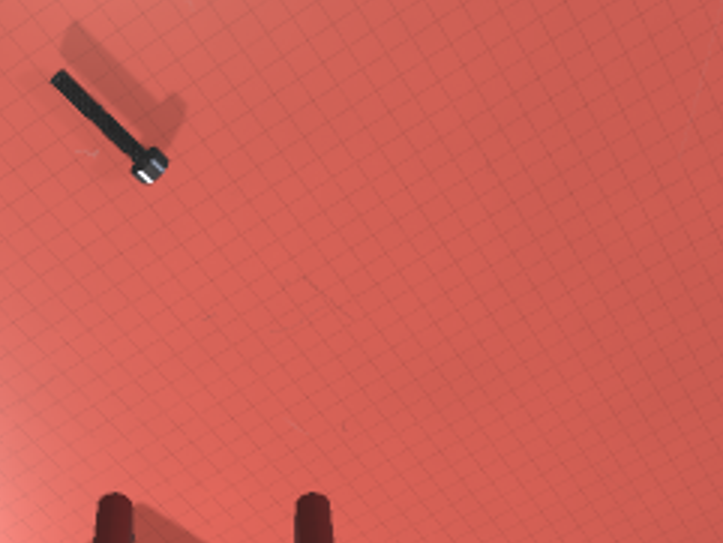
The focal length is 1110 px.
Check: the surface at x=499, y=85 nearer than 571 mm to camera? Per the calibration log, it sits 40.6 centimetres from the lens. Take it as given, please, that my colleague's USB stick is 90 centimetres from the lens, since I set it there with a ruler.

yes

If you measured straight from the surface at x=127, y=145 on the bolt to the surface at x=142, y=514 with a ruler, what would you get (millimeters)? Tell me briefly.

Straight line: 181 mm.

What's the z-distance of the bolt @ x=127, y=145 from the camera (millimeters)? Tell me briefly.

378 mm from the camera.

